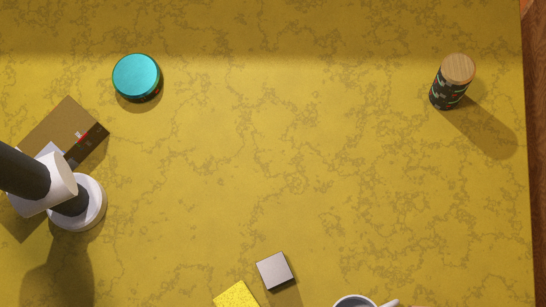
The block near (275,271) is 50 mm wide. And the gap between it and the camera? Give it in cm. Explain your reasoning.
True size ≈ 5.0 cm, as given
Edge pixels: (261, 277), (288, 265)
Size in pixels = sqrt((288 - 261)^2 + (277 - 265)^2) = 30 px
Focal length ≈ 670 px
Depth = focal length * true size / size in pixels = 670 * 5.0 / 30 = 111.7 cm
